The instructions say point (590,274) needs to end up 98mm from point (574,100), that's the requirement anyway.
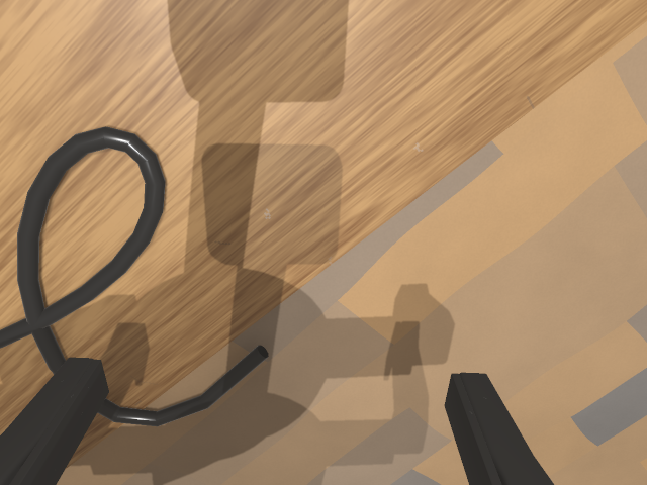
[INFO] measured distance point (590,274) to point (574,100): 72mm
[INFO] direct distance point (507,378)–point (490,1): 152mm
